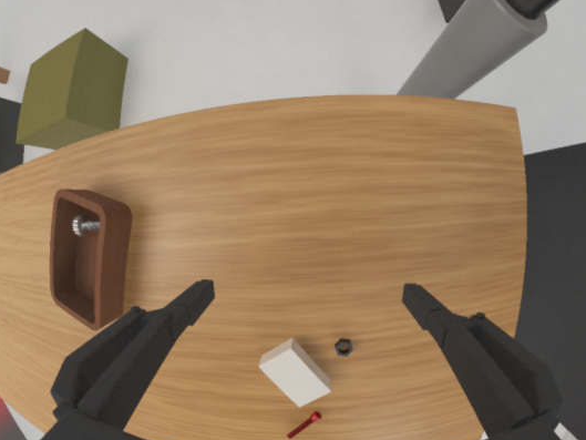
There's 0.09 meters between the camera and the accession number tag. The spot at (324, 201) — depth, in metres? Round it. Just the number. 0.19
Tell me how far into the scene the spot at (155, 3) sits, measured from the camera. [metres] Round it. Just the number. 1.01
